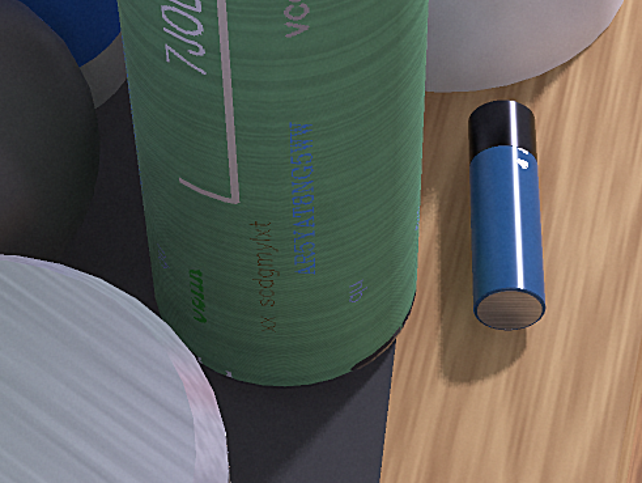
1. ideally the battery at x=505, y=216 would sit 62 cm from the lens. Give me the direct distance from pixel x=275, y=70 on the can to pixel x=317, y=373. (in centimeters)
8.7 centimetres
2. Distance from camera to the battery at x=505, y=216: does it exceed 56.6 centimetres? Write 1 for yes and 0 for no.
0
